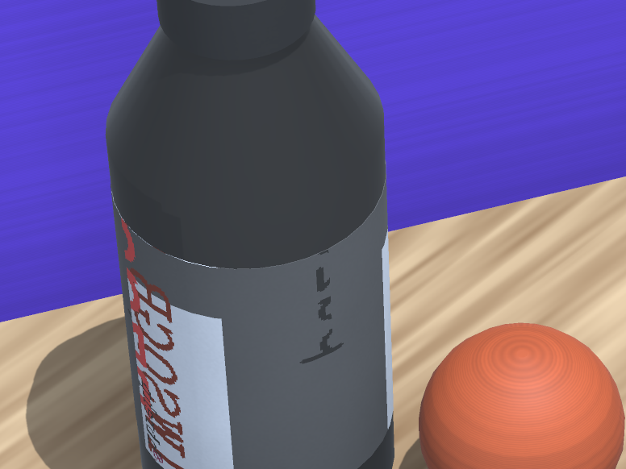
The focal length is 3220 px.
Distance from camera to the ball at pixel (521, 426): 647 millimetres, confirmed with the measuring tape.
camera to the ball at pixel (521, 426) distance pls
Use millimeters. 647 millimetres
